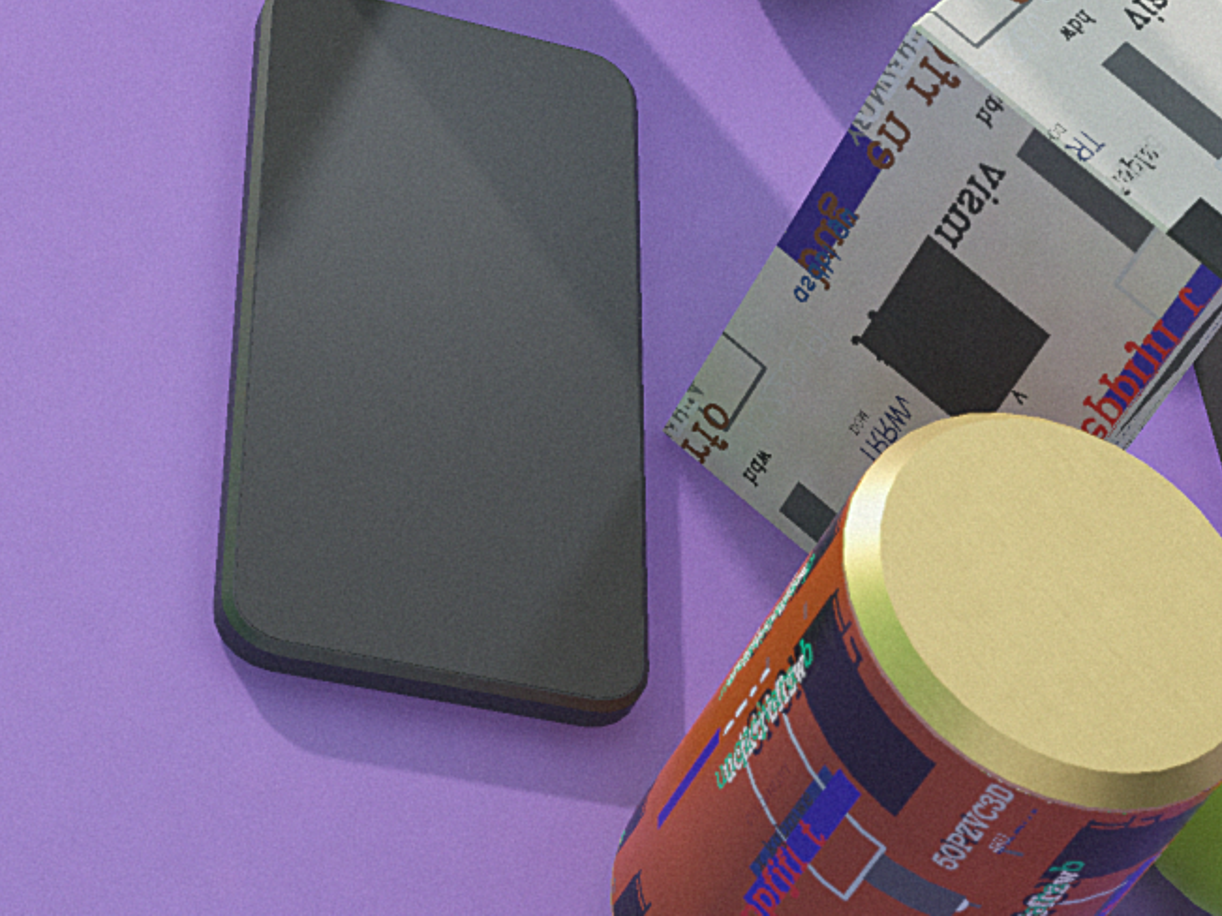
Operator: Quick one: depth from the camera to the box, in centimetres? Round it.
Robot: 65 centimetres.
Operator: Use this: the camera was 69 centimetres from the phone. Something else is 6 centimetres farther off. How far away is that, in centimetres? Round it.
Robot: 75 centimetres.
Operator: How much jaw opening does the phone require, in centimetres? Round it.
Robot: 8 centimetres.
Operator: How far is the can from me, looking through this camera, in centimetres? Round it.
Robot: 56 centimetres.
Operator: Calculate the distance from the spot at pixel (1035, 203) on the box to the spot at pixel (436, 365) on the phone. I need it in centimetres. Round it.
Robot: 12 centimetres.
